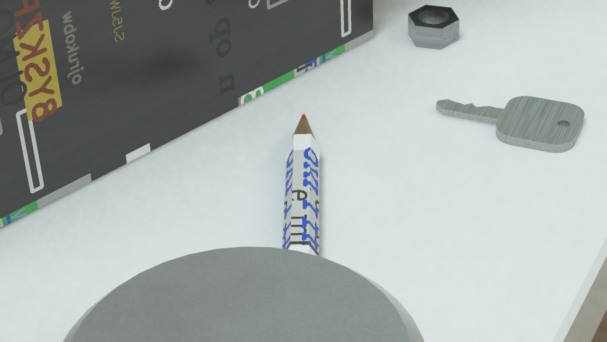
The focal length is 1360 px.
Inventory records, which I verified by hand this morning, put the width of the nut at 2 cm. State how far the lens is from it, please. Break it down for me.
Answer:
Physical size ≈ 2.0 cm (your figure)
Edges: (408, 26), (458, 28)
Size in pixels = sqrt((458 - 408)^2 + (28 - 26)^2) = 50 px
Distance from the camera = focal length * physical size / size in pixels = 1360 * 2.0 / 50 = 54.4 cm
